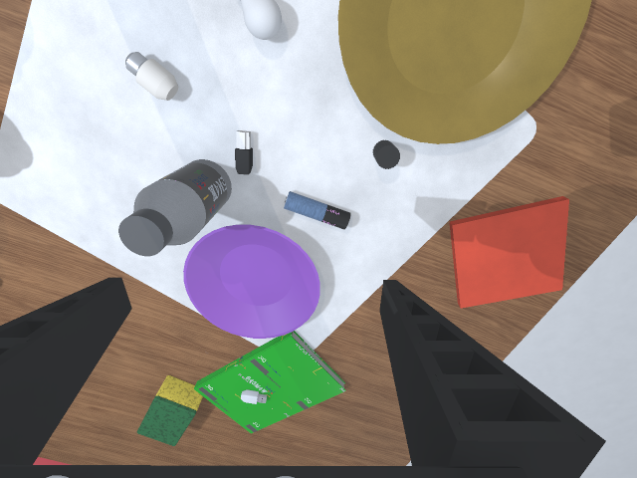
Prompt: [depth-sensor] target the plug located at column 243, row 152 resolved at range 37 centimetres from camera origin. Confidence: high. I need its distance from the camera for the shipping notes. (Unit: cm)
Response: 37 centimetres

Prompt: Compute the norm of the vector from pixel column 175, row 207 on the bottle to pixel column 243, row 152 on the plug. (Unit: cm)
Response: 11.7 centimetres

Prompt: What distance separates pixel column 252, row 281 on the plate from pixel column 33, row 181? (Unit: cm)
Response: 32 centimetres

